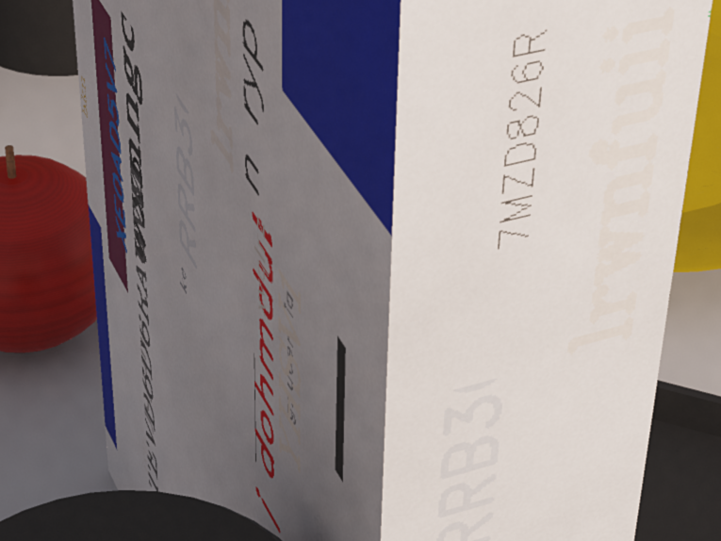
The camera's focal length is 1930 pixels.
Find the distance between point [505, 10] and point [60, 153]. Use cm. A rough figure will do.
42 centimeters
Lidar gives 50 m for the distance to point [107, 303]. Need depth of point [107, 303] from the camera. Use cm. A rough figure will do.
That 50 m doesn't fit this picture. I'd estimate 50 centimeters.
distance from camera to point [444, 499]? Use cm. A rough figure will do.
34 centimeters
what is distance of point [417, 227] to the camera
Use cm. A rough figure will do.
30 centimeters
